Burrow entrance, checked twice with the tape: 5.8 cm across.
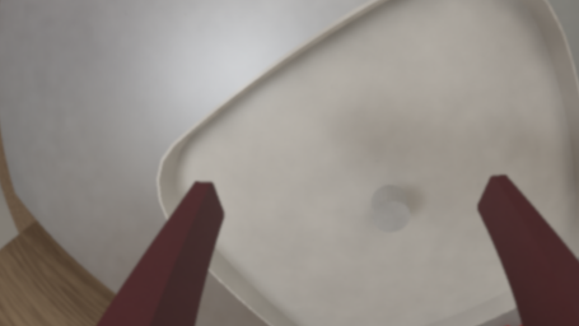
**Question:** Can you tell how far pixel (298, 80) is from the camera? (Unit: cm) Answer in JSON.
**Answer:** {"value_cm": 15.3}

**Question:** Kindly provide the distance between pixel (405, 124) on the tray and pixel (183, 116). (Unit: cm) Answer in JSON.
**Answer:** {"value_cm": 15.3}

